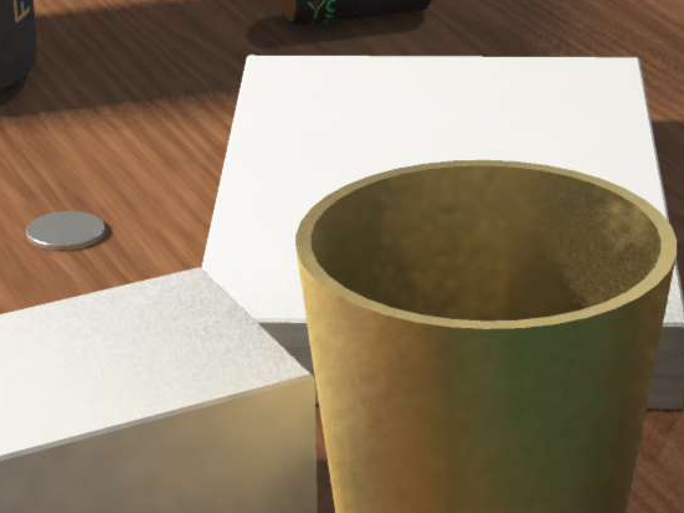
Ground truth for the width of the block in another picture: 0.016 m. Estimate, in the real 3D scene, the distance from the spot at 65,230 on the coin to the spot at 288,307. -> About 0.116 m, straight-line.
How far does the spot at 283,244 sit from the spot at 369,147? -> That's roughly 0.066 m.
